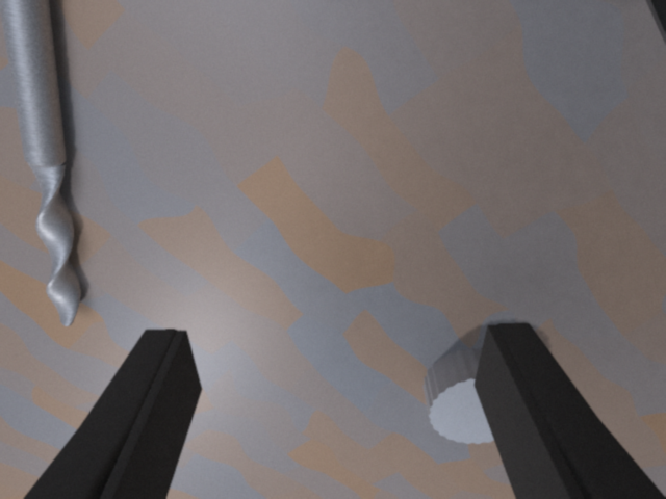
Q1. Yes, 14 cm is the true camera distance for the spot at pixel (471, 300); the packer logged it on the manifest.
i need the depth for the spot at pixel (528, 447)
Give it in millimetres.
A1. 56 mm

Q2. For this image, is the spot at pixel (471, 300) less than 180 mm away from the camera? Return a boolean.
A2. True

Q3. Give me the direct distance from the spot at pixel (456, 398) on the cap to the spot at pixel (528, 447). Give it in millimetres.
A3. 94 mm

